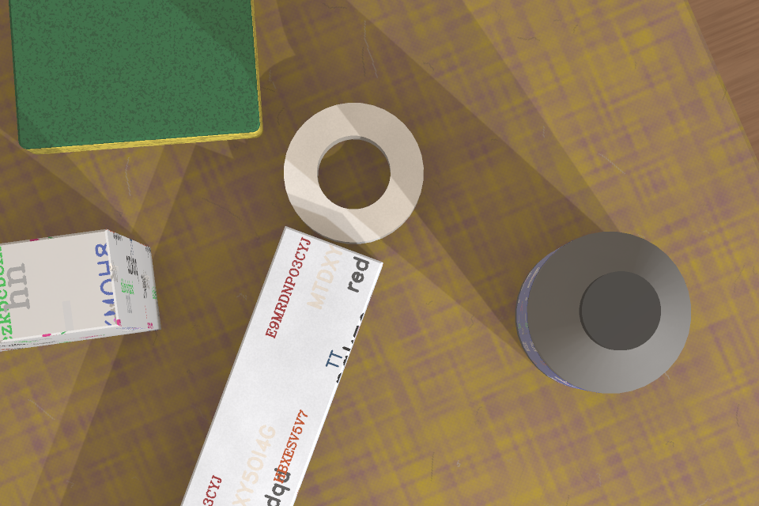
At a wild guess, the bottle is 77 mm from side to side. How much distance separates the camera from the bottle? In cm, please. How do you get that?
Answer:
True size ≈ 6.4 cm
Opposite edges: (603, 232), (603, 393)
Size in the image = 393 - 232 = 161 px
Focal length ≈ 2490 px
Distance = focal length · true size / size in the image = 2490 · 6.4 / 161 = 99.0 cm
